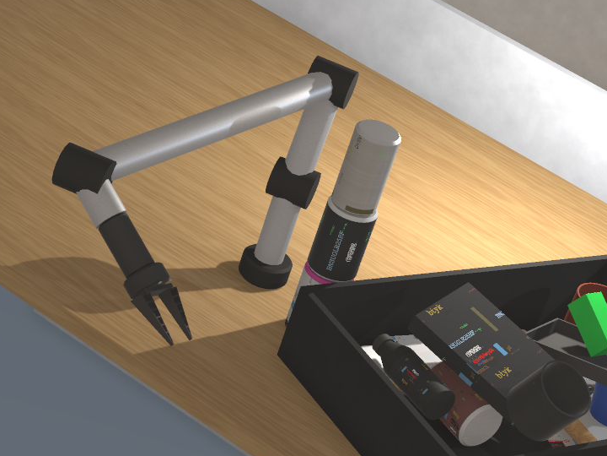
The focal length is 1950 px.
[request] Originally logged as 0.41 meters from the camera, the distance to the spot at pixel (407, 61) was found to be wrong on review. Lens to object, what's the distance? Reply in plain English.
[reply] It's 3.62 meters away.
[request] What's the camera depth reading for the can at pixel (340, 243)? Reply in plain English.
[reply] Somewhere near 2.72 meters.
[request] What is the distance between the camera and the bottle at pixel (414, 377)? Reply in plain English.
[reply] Depth: 2.67 meters.
